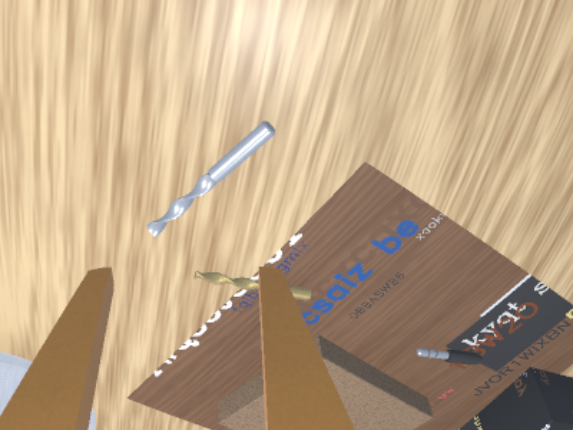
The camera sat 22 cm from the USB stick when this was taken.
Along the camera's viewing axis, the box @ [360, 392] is 49.7 cm out.
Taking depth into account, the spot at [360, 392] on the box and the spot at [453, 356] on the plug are 8.4 cm apart.
